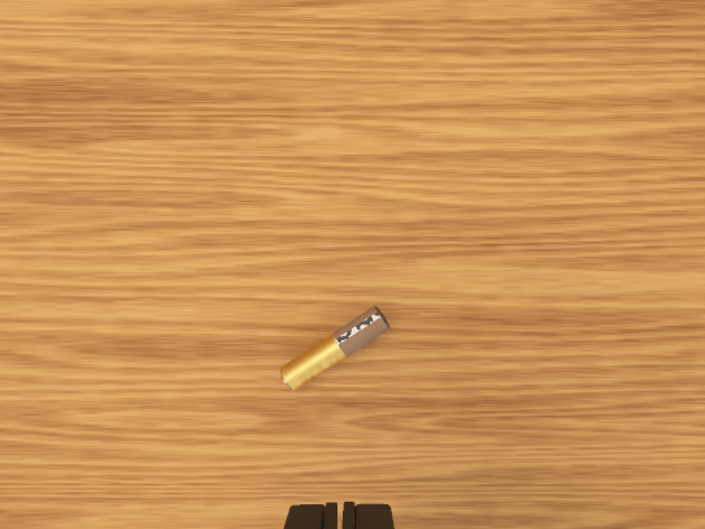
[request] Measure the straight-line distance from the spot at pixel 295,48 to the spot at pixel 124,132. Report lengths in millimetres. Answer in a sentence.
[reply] Taking depth into account, the spot at pixel 295,48 and the spot at pixel 124,132 are 71 mm apart.
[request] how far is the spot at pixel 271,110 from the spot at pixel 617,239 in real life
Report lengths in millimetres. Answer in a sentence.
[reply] The direct distance between the spot at pixel 617,239 and the spot at pixel 271,110 works out to 139 mm.
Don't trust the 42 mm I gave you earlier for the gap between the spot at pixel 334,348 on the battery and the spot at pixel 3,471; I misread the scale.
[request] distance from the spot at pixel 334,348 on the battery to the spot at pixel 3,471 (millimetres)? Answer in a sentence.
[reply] The straight-line distance between the spot at pixel 334,348 on the battery and the spot at pixel 3,471 is 141 mm.
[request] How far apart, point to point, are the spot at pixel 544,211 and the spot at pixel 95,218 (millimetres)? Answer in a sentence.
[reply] Going straight from the spot at pixel 544,211 to the spot at pixel 95,218 covers 170 mm.
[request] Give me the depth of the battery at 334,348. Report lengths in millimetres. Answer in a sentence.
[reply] The camera sees the battery at 334,348 at a depth of 304 mm.
